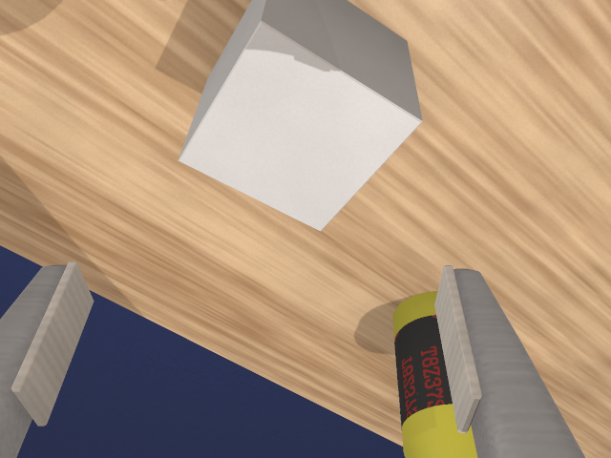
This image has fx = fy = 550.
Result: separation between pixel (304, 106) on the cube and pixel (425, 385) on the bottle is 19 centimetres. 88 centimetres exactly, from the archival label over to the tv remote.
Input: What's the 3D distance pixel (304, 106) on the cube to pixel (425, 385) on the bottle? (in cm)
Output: 19
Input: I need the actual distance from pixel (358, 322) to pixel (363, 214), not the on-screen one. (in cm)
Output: 10
